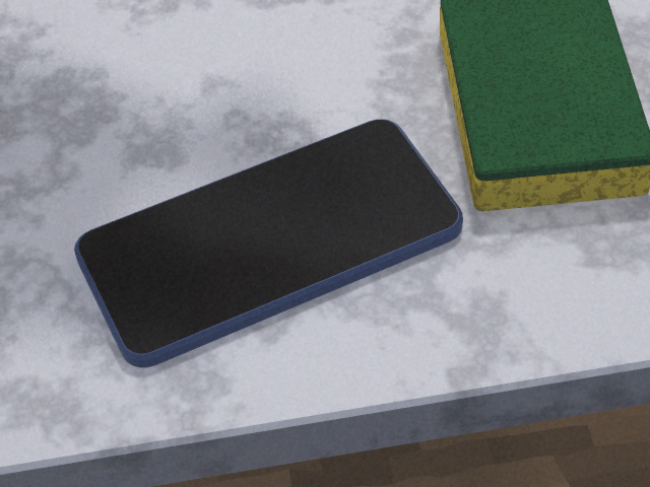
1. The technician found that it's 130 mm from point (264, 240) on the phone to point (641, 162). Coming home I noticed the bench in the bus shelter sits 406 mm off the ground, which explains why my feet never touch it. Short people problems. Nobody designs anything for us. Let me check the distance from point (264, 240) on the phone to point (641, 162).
130 mm
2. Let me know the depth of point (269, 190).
482 mm
